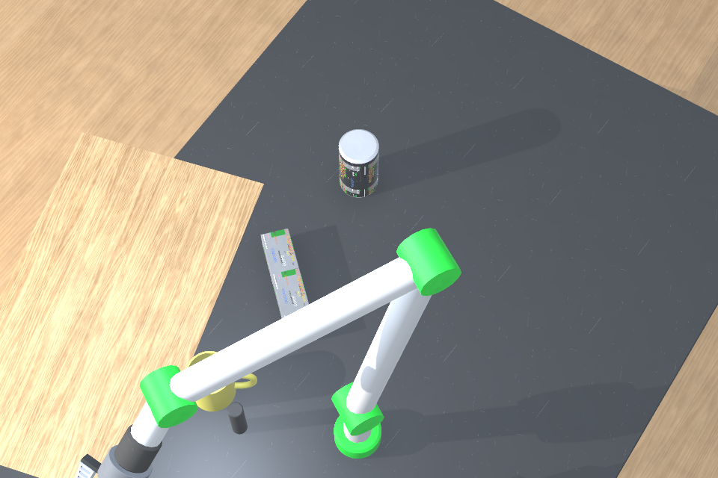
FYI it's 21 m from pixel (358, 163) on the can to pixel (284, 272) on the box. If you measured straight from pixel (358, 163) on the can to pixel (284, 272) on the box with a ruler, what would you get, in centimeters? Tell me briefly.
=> 21 m can't be right. It looks like about 21 cm.
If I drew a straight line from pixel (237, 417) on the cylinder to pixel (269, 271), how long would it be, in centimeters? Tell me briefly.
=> Estimated: 29 cm.
